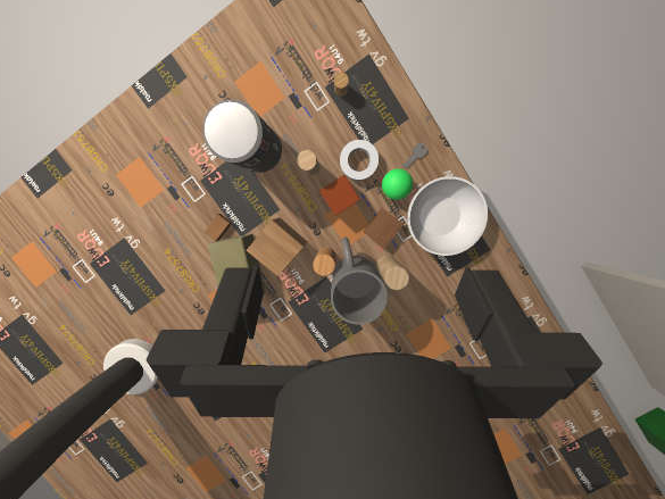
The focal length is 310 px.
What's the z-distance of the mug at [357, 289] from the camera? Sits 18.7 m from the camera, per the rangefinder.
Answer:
Roughly 18.7 inches. The 18.7 m figure must have the wrong number or unit.
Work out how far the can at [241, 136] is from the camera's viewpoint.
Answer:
13.1 inches
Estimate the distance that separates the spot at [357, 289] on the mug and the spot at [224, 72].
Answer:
14.6 inches
